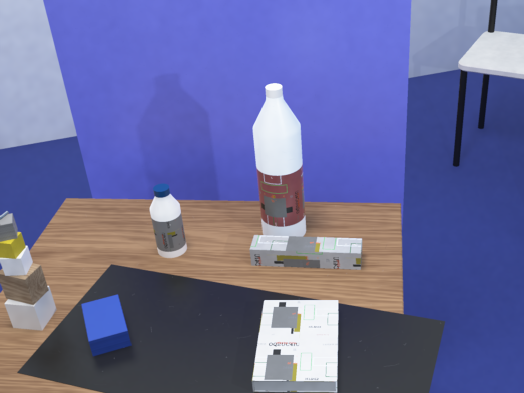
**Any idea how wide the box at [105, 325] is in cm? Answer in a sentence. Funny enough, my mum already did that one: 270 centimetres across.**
About 6.2 centimetres, going by the photo. Is 270 centimetres a typo?

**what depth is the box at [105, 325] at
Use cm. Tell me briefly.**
Estimated at 117.4 centimetres.

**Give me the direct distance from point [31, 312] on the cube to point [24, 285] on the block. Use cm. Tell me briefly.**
Close to 5.9 centimetres.

